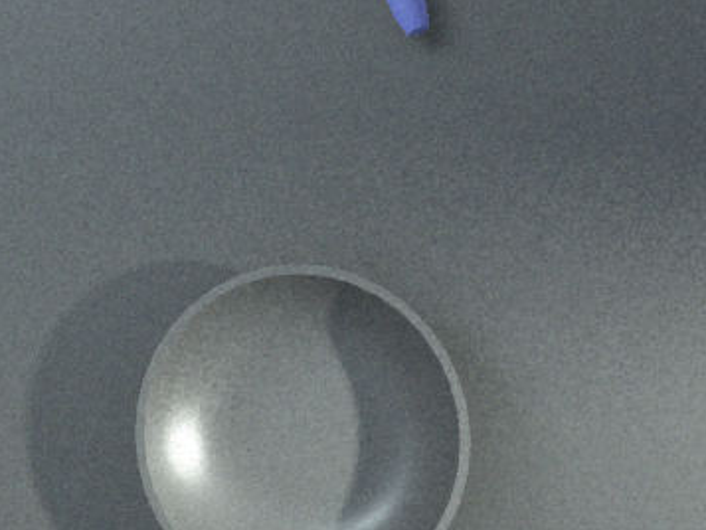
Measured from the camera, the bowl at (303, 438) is 0.389m away.
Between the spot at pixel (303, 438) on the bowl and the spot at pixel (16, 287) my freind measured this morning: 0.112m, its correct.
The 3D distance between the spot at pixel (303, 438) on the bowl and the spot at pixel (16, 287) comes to 0.112m.
